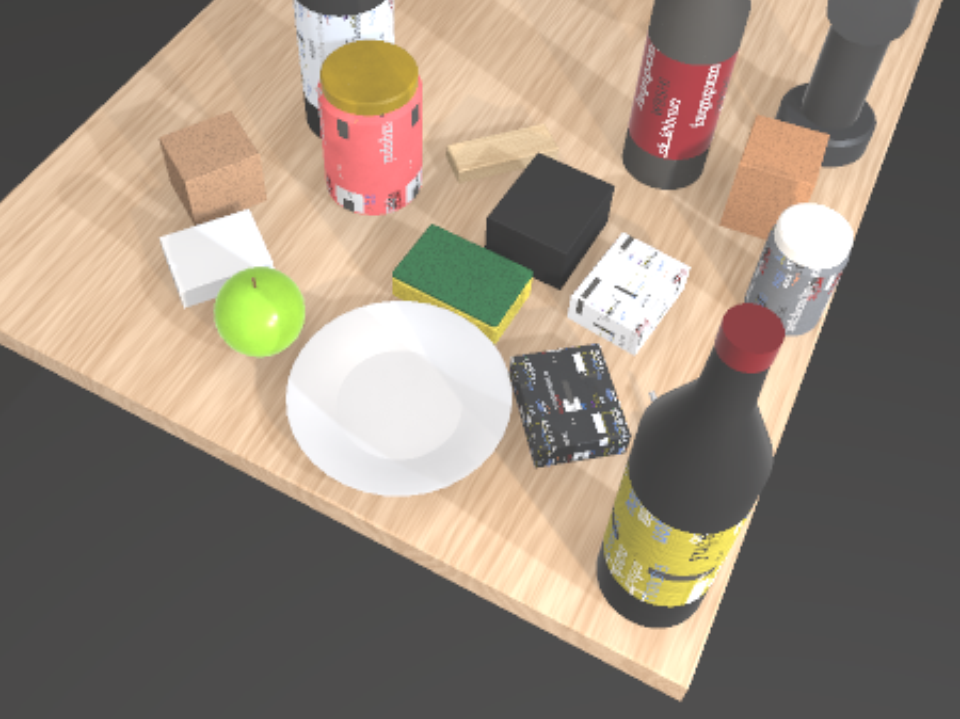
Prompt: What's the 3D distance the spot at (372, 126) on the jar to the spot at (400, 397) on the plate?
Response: 220 mm

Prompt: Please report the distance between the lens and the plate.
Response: 839 mm

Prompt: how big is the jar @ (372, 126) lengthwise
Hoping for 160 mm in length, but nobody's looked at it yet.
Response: 152 mm

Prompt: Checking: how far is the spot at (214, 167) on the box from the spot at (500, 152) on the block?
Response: 262 mm

